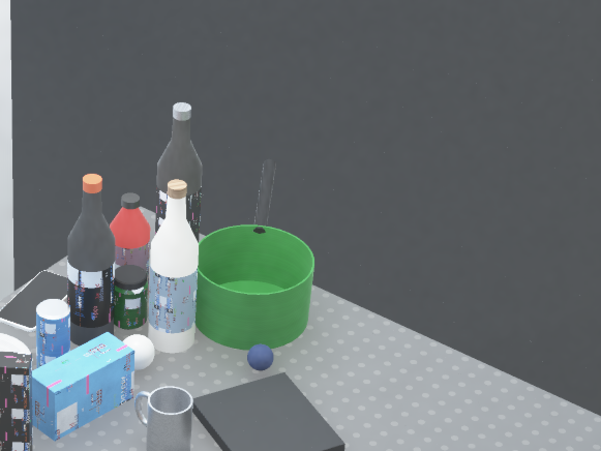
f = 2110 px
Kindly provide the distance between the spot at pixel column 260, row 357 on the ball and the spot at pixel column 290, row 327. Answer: About 0.1 m.
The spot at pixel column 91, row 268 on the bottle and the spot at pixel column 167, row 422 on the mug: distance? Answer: Looks like 0.32 m.
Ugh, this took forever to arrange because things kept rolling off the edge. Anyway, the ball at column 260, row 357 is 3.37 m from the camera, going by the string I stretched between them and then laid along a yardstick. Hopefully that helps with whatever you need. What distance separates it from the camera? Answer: You said it's 3.37 m.
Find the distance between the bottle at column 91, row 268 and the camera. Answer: Depth: 3.33 m.
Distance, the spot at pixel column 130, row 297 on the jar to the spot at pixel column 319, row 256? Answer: I get 1.67 m.
